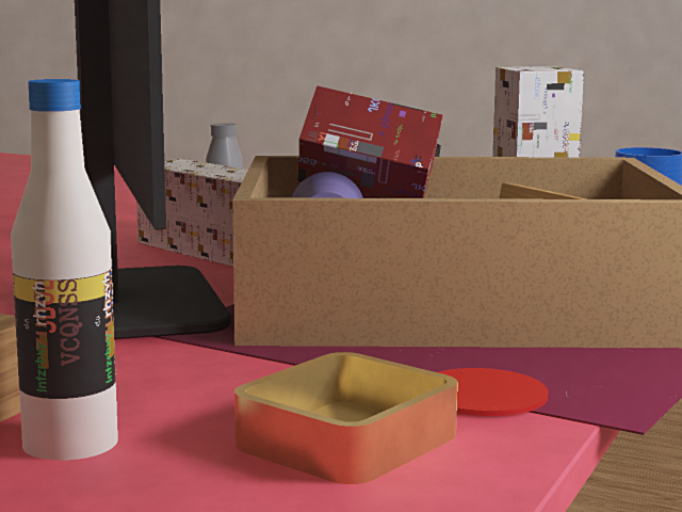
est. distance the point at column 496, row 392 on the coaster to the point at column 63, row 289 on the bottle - 31.8 cm
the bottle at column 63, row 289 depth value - 72 cm
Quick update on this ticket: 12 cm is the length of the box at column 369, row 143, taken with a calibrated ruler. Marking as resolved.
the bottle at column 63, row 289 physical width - 5.6 cm
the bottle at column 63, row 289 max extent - 22.4 cm
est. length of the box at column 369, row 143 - 12 cm
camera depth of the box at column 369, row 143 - 106.9 cm
